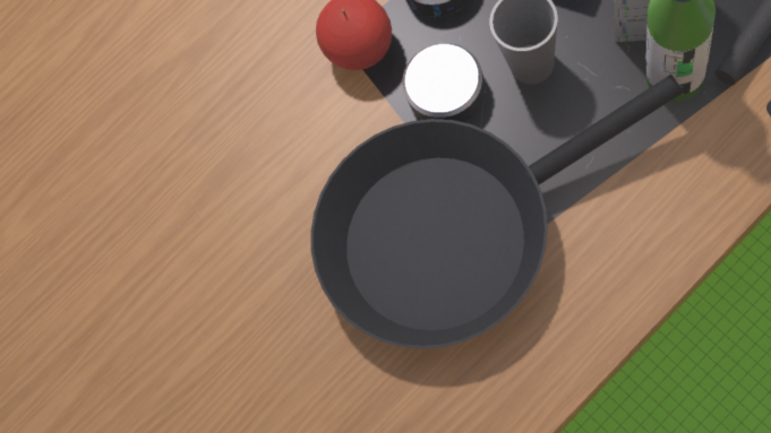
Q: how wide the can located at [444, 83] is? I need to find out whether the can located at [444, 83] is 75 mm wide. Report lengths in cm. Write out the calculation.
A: Depth ≈ 114.1 cm
Edge pixels: (403, 82), (483, 82)
Span in the image = 483 - 403 = 80 px
Focal length ≈ 1090 px
Physical span = depth * span in the image / focal length = 114.1 * 80 / 1090 = 8.4 cm
